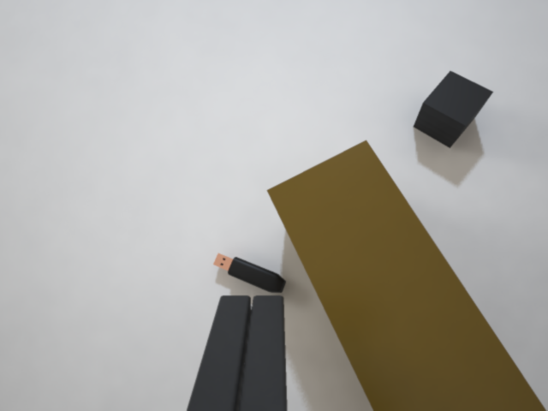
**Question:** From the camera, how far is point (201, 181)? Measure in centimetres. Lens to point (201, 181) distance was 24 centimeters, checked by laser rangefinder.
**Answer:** 24

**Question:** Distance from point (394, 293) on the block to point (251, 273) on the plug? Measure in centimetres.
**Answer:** 9

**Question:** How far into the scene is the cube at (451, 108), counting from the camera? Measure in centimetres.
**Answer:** 19

